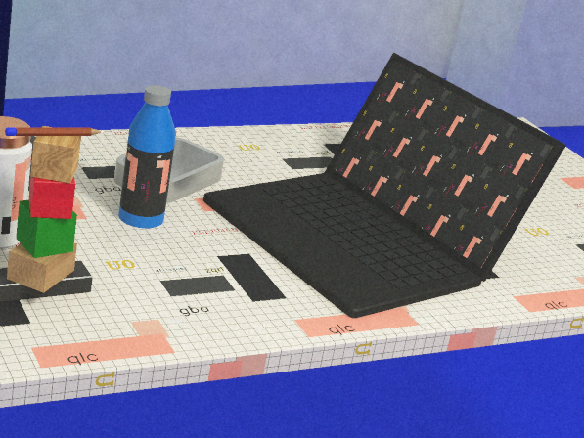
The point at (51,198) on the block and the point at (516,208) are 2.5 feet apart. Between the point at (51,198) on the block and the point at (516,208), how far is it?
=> 2.5 feet
